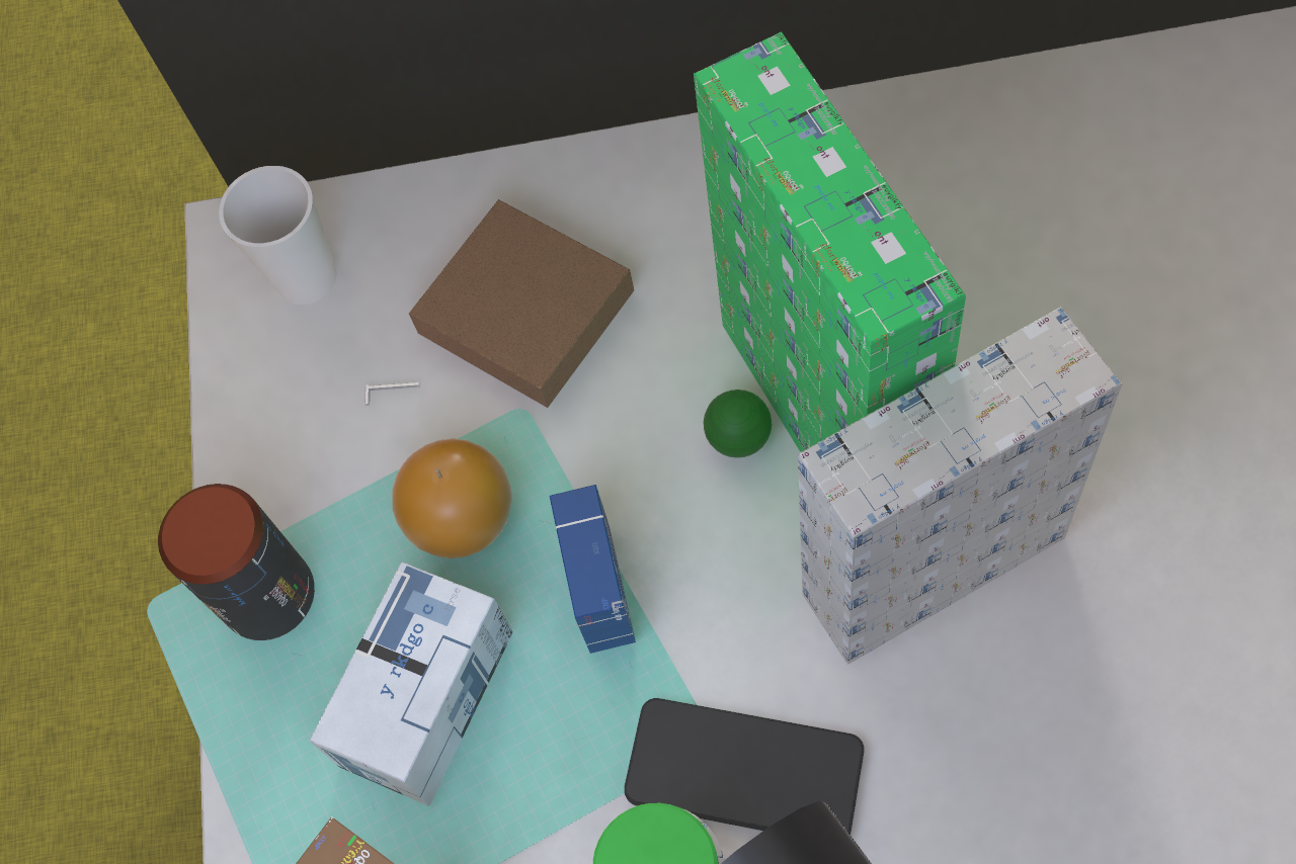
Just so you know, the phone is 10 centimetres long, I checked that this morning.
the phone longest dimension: 10 centimetres.
